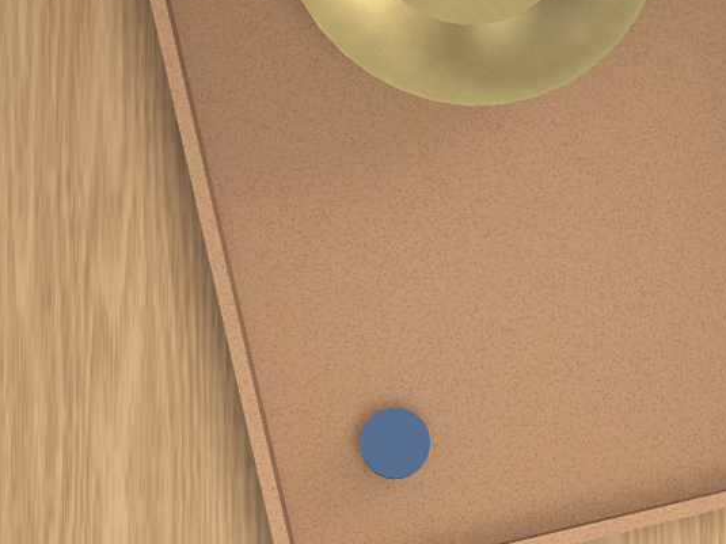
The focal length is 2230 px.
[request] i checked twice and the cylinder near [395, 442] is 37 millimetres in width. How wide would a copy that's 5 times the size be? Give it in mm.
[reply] 185
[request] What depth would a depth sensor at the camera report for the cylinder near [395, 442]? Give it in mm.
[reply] 1192
